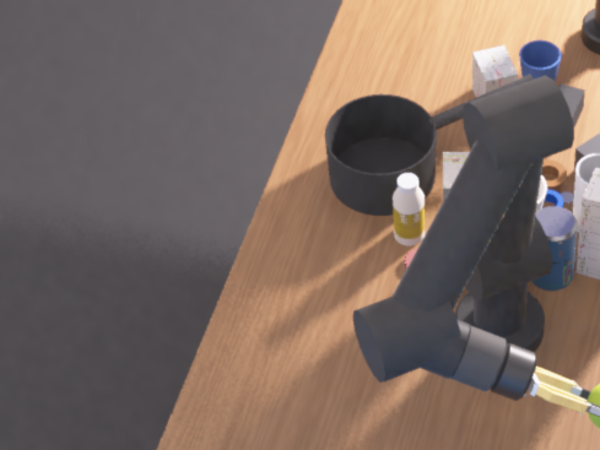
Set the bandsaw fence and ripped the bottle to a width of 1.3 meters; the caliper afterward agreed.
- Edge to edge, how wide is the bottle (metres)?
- That 1.3 meters doesn't fit this picture. I'd estimate 0.05 meters.
